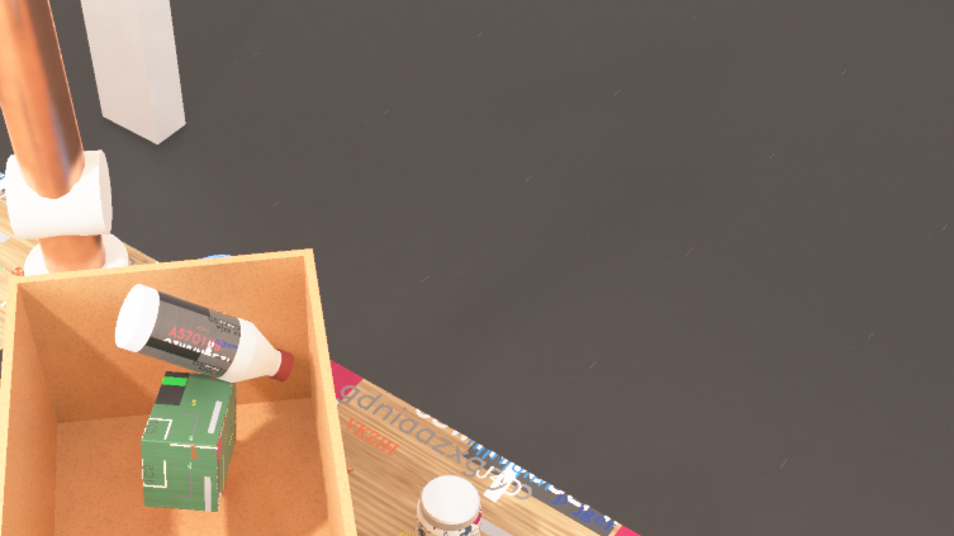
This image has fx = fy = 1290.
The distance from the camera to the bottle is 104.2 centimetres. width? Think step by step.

Depth ~ 104.2 cm (given)
Edges: (196, 371), (216, 310)
Apparent span = sqrt((216 - 196)**2 + (371 - 310)**2) = 64 px
Physical span = depth * apparent span / focal length = 104.2 * 64 / 1290 = 5.2 cm
